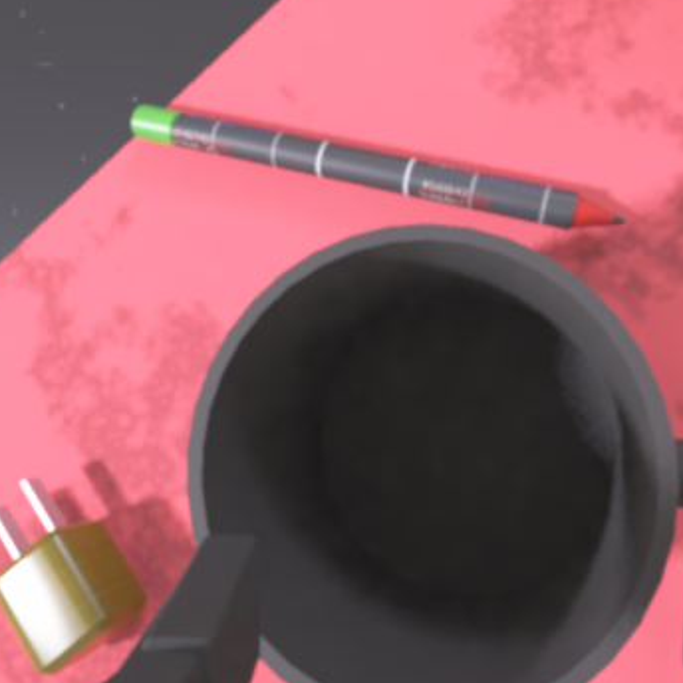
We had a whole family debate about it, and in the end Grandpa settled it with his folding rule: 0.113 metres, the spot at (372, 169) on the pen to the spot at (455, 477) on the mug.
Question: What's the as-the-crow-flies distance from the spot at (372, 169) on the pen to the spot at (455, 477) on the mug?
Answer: 0.113 metres

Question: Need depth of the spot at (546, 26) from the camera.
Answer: around 0.261 metres

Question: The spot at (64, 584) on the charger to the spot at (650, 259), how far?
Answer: around 0.228 metres

